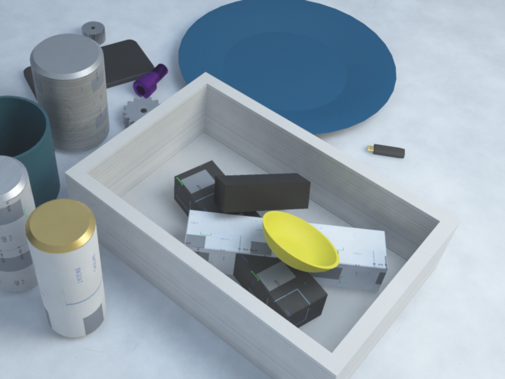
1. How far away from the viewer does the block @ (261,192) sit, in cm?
about 63.3 centimetres
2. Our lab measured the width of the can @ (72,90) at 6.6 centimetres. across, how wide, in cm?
6.6 centimetres
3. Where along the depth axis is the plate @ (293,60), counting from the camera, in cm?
about 79.8 centimetres
